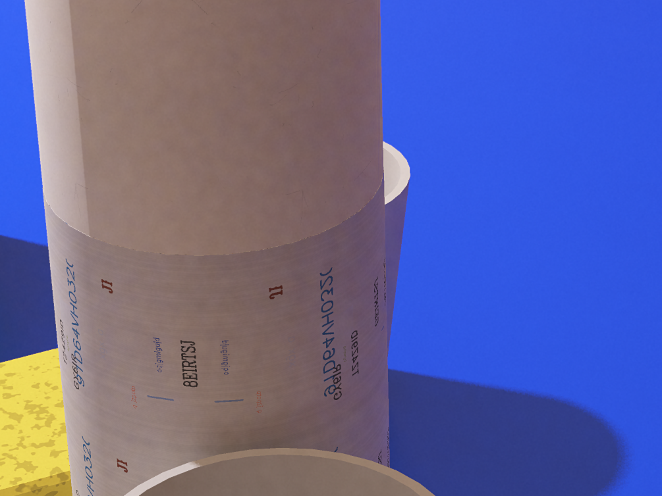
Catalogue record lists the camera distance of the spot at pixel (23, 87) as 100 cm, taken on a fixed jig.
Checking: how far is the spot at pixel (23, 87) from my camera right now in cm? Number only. 100
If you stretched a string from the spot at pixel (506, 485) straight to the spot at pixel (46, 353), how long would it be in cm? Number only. 14.7
